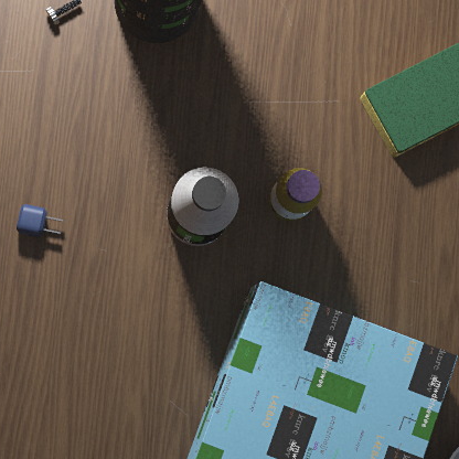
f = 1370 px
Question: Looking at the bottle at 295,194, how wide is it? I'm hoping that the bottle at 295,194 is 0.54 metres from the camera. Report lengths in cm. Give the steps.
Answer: Depth: about 130.0 cm
Opposite edges: (279, 179), (310, 210)
Size in pixels = sqrt((310 - 279)^2 + (210 - 179)^2) = 44 px
Actual size = depth * size in pixels / focal length = 130.0 * 44 / 1370 = 4.2 cm
